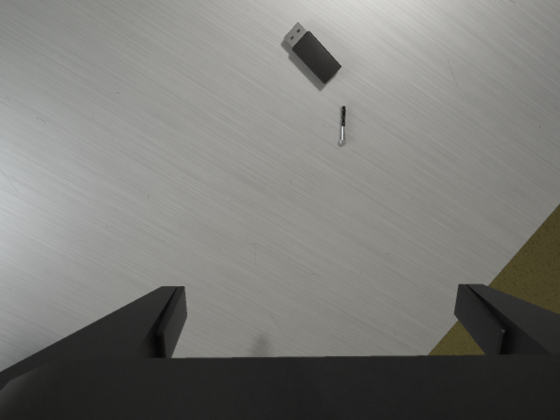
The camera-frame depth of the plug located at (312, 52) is 26 cm.
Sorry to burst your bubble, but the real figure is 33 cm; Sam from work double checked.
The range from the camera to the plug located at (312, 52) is 33 cm.
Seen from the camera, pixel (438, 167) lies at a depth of 37 cm.
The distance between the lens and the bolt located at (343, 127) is 36 cm.
